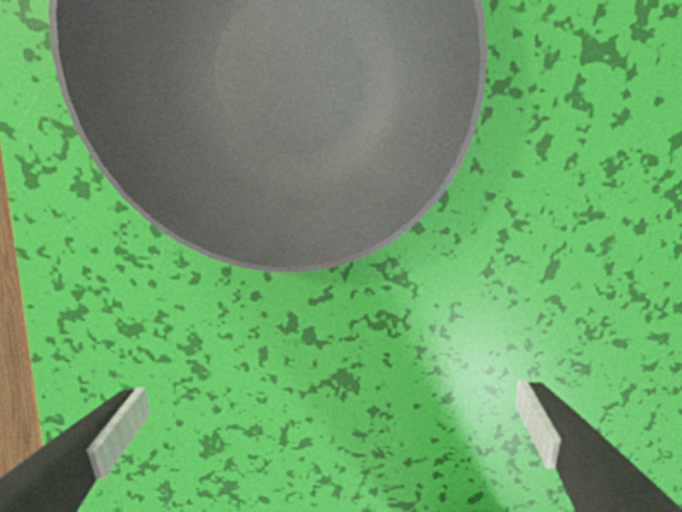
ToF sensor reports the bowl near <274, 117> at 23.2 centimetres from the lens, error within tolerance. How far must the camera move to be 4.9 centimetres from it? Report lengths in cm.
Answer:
18.3
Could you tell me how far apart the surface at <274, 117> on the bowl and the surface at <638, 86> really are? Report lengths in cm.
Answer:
19.8
